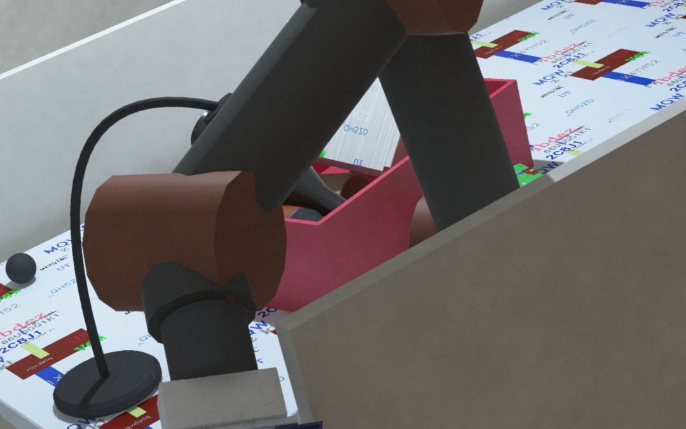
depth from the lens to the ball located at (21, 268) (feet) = 7.2
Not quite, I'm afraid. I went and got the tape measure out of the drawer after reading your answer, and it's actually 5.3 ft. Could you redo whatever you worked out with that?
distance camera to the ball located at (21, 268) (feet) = 5.3
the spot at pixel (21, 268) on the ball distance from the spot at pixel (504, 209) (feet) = 2.5
